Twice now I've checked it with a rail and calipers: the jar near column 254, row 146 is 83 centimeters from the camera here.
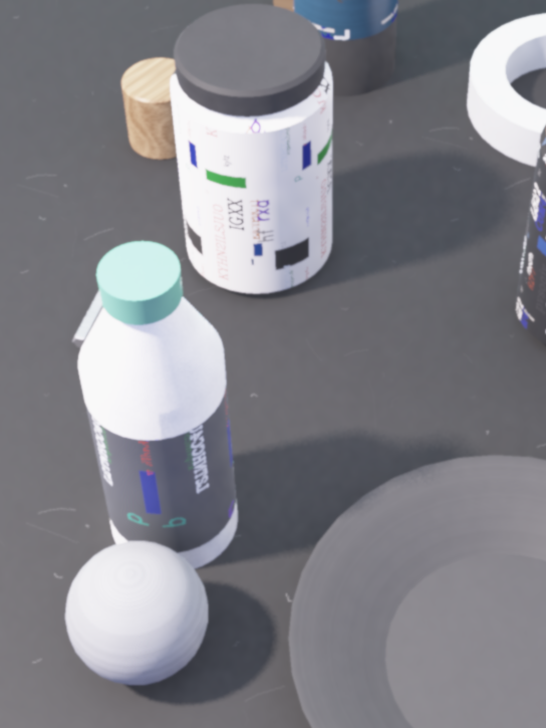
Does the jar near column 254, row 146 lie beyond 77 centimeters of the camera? Yes.
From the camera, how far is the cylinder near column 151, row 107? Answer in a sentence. The depth is 99 centimeters.
